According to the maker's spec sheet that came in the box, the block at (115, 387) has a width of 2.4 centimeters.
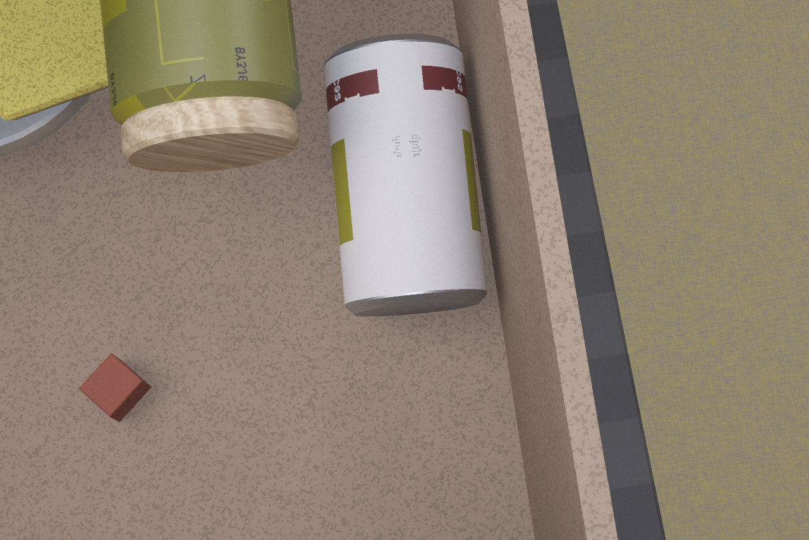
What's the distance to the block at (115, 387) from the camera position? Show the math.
Physical size ≈ 2.4 cm (given)
Edge pixels: (95, 370), (134, 405)
Apparent size = sqrt((134 - 95)^2 + (405 - 370)^2) = 52 px
Focal length ≈ 1210 px
Depth = focal length * physical size / apparent size = 1210 * 2.4 / 52 = 55.8 cm
